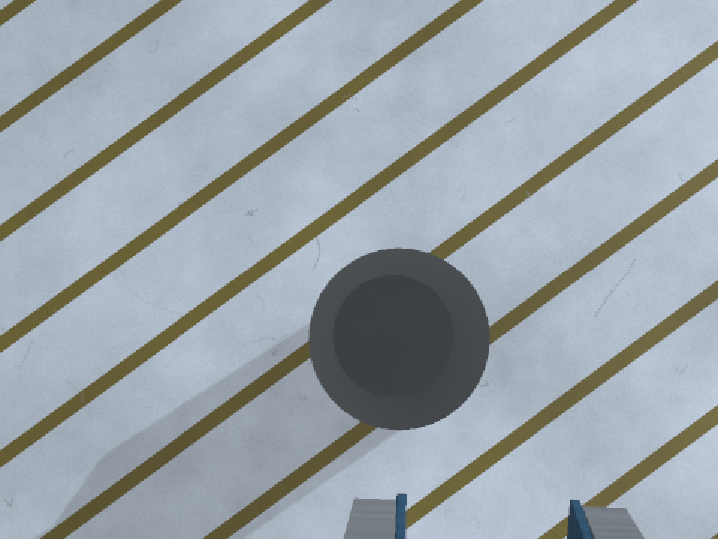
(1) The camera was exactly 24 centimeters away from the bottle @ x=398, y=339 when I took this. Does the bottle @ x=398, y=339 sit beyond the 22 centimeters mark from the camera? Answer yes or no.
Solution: Yes
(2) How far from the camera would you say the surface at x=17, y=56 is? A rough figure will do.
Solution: Approximately 40 centimeters
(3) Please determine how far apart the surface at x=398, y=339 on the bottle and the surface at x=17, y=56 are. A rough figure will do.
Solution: Approximately 26 centimeters
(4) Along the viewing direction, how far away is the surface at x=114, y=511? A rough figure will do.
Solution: Approximately 38 centimeters
